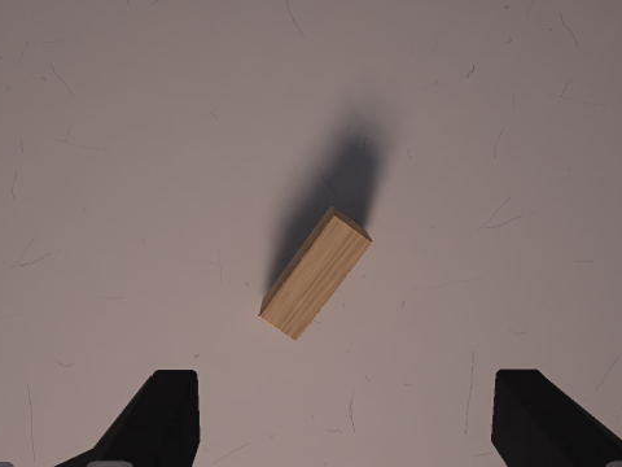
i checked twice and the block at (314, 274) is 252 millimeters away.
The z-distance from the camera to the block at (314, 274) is 252 millimeters.
